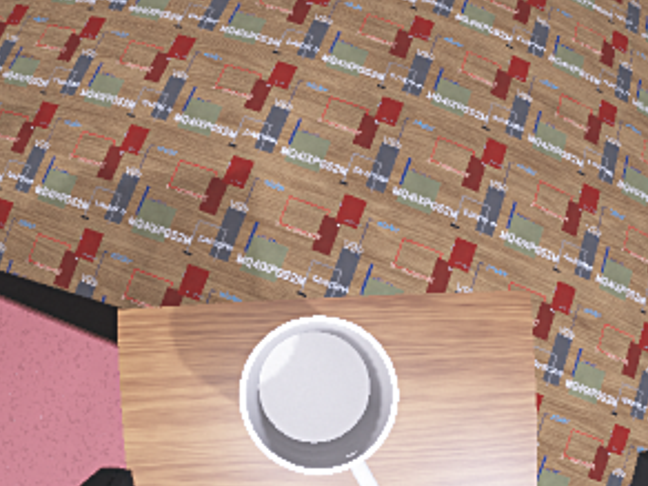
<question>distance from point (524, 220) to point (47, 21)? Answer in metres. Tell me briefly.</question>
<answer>About 1.527m apart.</answer>
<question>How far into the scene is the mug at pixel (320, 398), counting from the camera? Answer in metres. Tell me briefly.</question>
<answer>0.401m or so.</answer>
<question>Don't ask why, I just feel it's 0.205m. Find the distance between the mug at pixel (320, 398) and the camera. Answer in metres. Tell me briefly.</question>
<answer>Roughly 0.401m.</answer>
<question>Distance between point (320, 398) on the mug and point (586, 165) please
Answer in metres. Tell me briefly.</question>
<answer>~1.341m</answer>
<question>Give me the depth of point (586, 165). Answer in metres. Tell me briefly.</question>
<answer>1.452m, roughly.</answer>
